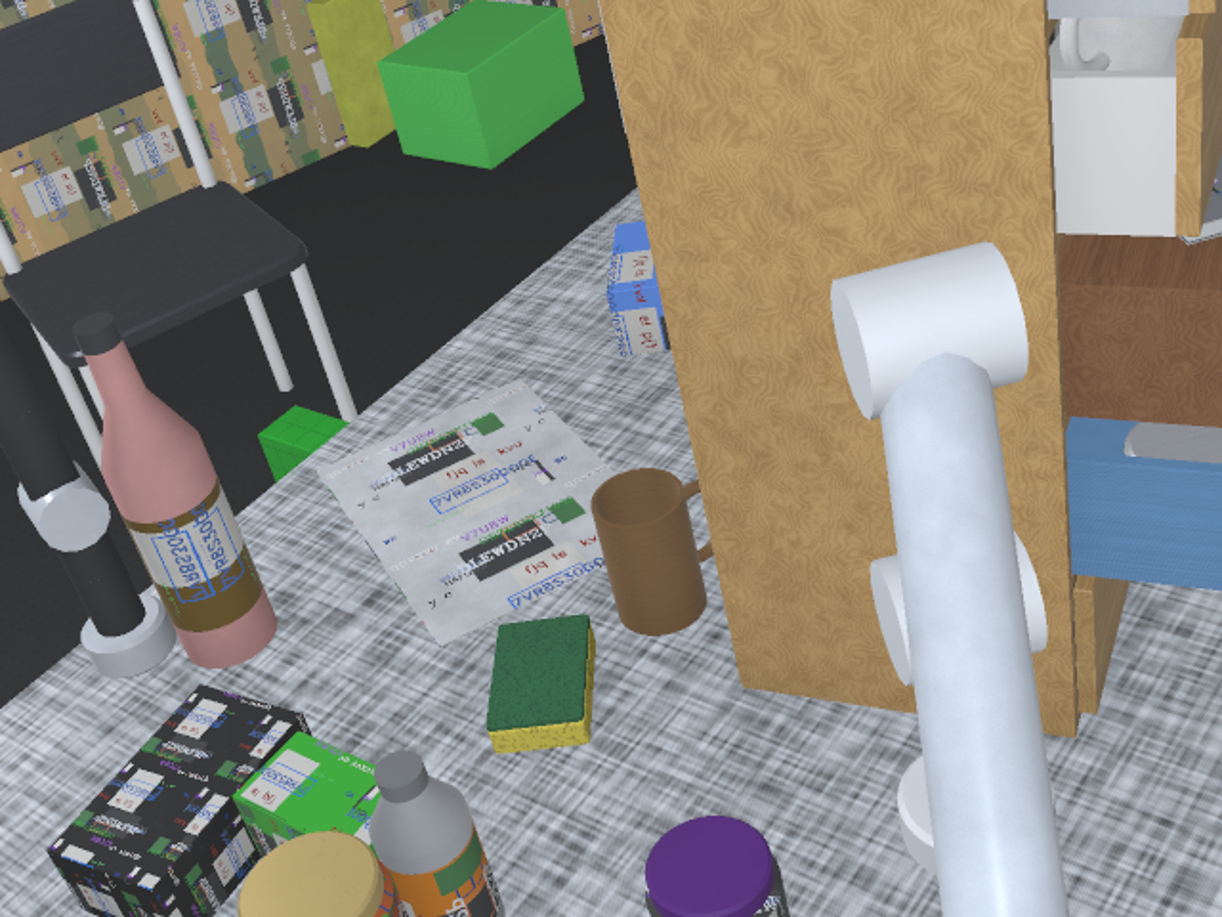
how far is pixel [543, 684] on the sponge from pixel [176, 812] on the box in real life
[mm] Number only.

264

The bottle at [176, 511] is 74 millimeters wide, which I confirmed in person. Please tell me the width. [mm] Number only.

74

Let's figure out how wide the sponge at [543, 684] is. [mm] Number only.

74

